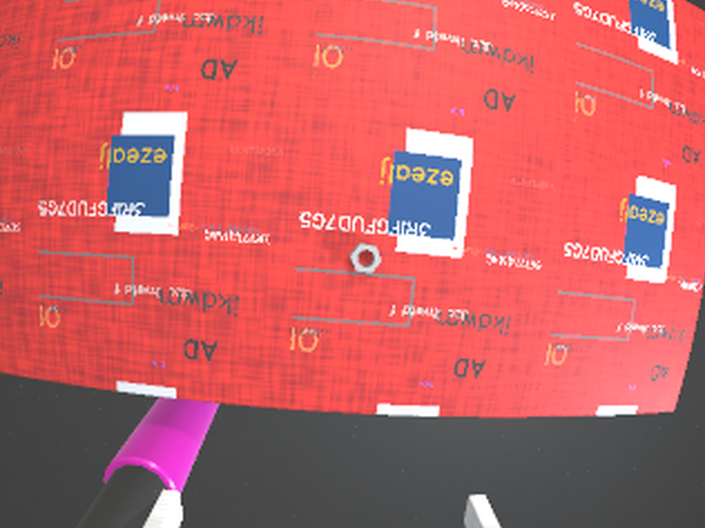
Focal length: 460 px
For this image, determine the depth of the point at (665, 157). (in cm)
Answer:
Approx. 46.3 cm
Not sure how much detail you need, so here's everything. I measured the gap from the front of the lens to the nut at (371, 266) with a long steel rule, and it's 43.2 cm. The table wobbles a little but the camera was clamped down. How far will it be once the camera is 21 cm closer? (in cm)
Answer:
22.2 cm
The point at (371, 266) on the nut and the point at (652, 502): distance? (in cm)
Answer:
Approx. 206.3 cm
